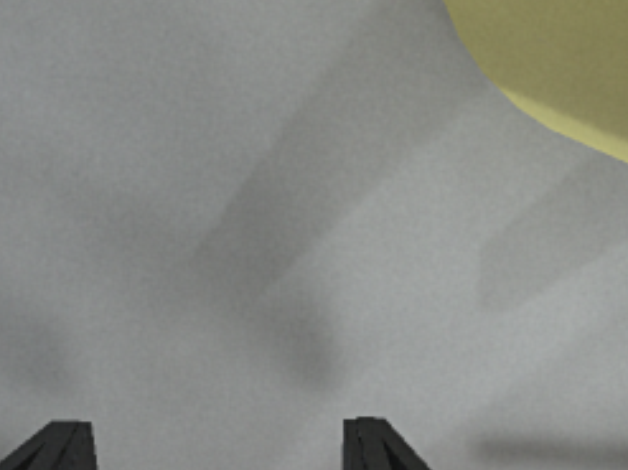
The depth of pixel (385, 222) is 4.3 inches.
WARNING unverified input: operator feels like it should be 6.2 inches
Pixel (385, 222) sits 4.3 inches from the camera.
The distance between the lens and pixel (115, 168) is 4.1 inches.
